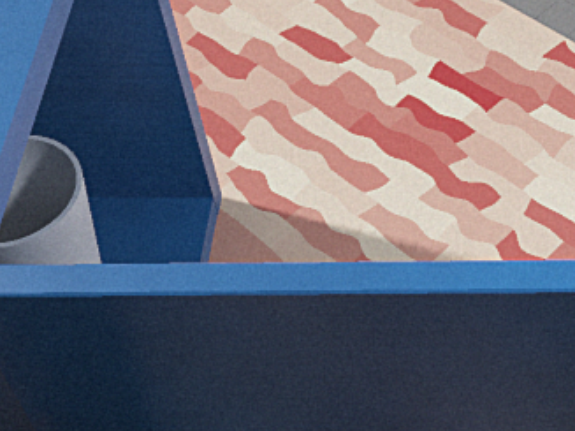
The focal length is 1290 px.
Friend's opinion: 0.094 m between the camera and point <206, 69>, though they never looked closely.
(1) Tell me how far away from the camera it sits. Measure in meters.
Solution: about 0.951 m
